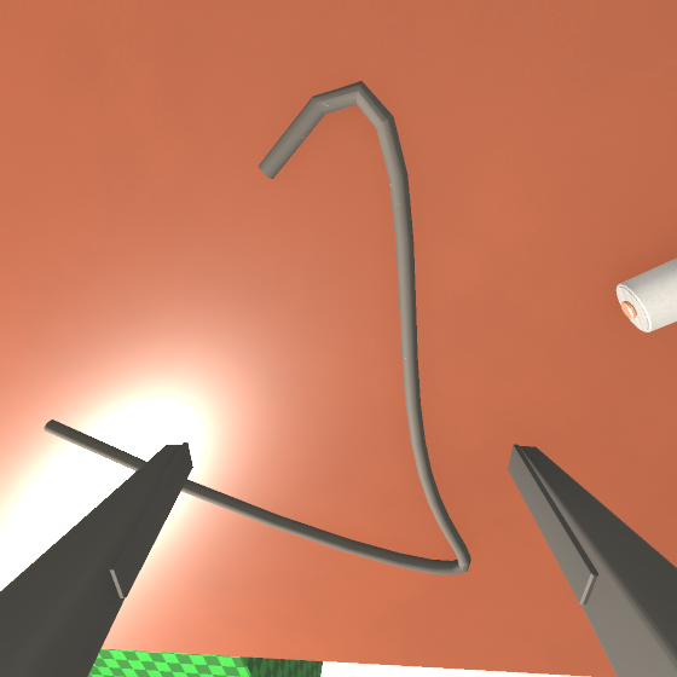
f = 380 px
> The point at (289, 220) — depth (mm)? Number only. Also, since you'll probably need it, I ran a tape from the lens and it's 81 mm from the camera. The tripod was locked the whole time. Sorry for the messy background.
81
